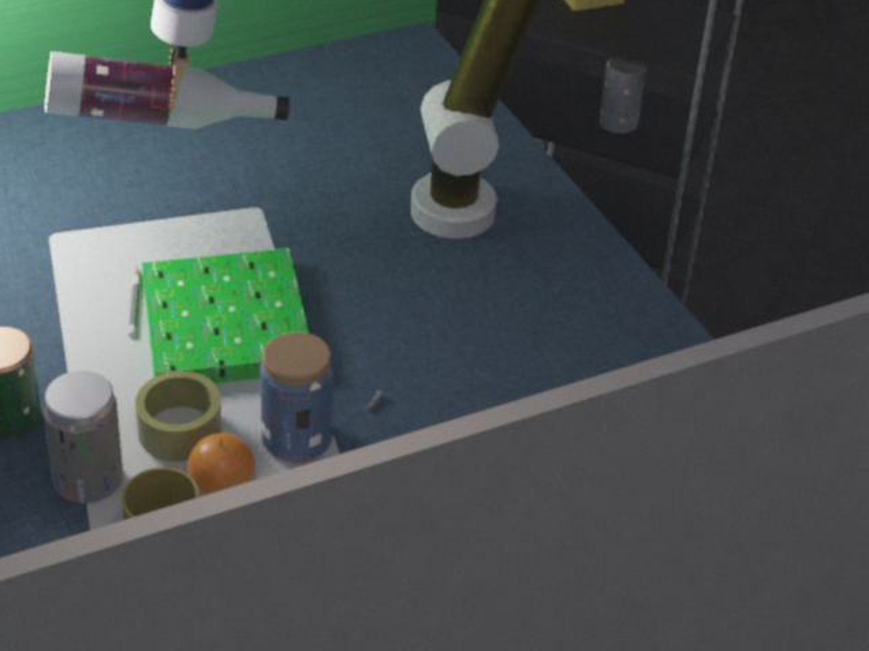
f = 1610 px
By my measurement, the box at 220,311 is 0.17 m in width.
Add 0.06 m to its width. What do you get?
0.23 m.
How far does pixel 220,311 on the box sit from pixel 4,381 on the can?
0.27 m.
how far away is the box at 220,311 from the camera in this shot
1.77 m.
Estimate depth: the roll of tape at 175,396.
1.67 m.
